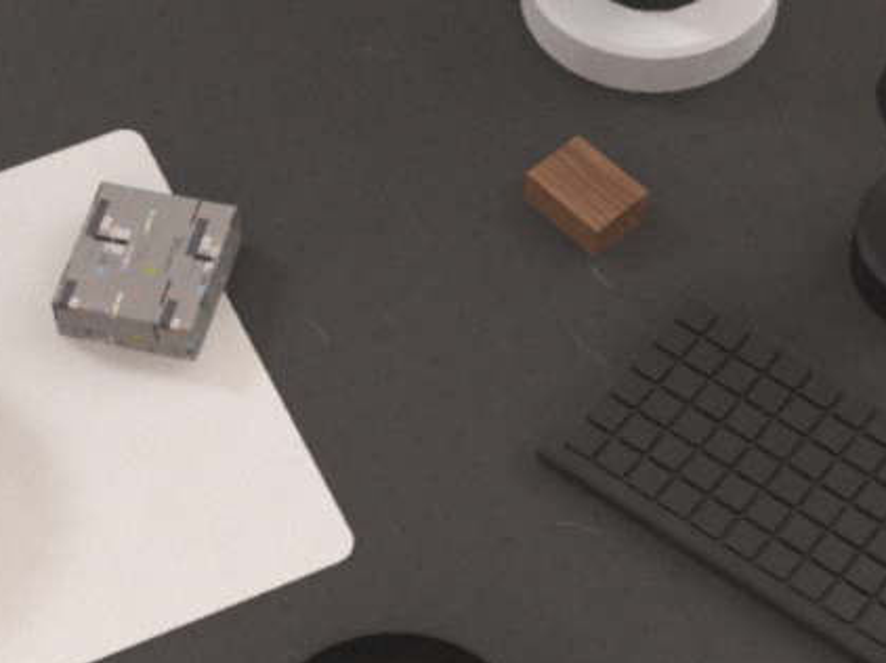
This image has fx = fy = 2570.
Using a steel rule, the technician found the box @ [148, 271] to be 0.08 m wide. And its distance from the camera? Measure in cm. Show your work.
True span = 8.0 cm (your figure)
Opposite edges: (71, 255), (224, 286)
Span in the image = √((224 - 71)² + (286 - 255)²) = 156 px
Distance = focal length × true span / span in the image = 2570 × 8.0 / 156 = 131.8 cm
